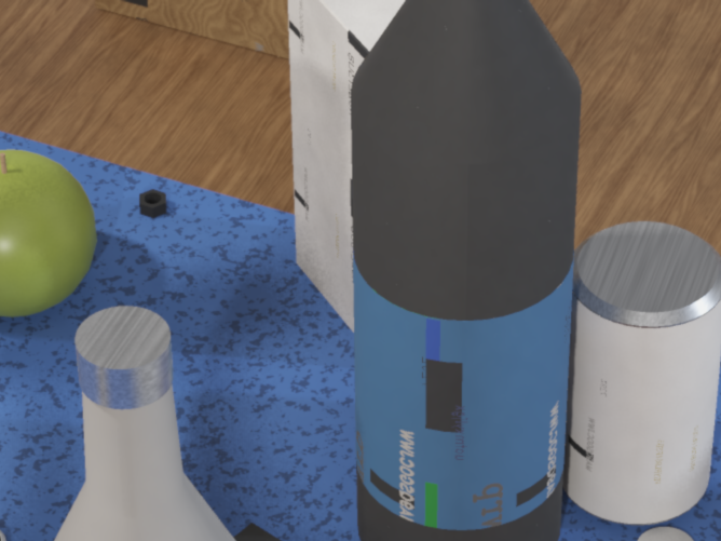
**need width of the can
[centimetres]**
About 6 cm.

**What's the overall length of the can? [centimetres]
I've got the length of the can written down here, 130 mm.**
13 cm.

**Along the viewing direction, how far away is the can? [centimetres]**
About 123 cm.

